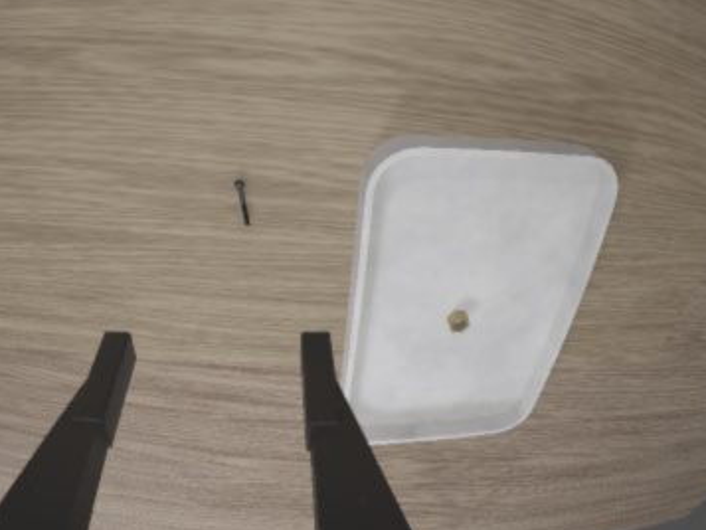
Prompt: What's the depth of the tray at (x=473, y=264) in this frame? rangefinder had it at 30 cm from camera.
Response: 30 cm

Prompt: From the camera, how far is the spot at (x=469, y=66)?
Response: approx. 23.5 cm

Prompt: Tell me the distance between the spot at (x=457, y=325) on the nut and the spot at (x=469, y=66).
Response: approx. 16 cm

